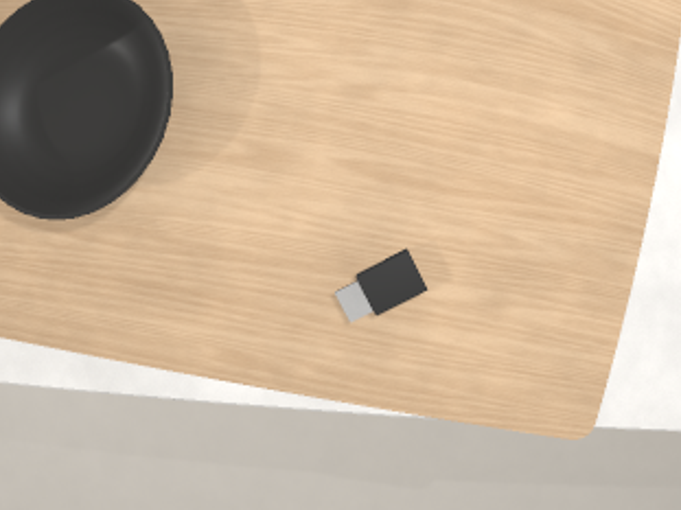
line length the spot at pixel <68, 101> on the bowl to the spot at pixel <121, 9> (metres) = 0.07
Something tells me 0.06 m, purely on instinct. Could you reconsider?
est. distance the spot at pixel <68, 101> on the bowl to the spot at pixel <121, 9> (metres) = 0.07
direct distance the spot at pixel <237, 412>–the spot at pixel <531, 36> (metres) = 1.04
